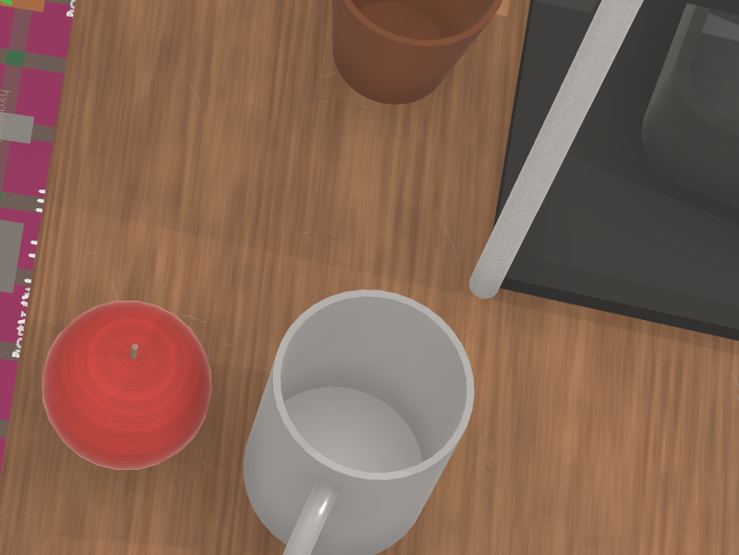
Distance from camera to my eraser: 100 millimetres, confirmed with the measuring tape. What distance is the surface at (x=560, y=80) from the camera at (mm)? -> Relative to the camera, the surface at (x=560, y=80) sits at a depth of 1246 millimetres.
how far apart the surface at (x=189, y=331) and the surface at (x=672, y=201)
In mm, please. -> Going straight from the surface at (x=189, y=331) to the surface at (x=672, y=201) covers 245 millimetres.
